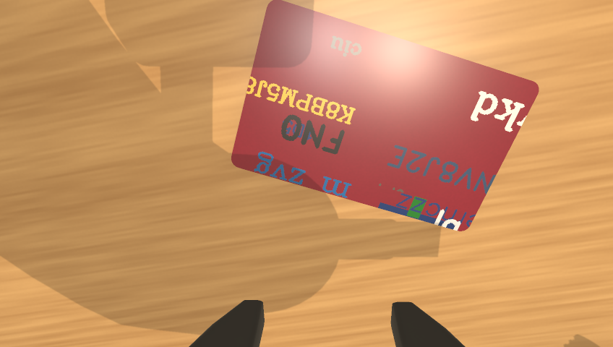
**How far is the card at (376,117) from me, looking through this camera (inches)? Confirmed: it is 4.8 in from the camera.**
4.8 in.

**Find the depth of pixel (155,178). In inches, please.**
5.2 in.

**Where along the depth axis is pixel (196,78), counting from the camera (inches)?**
4.7 in.

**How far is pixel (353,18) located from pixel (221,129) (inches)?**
2.1 in.

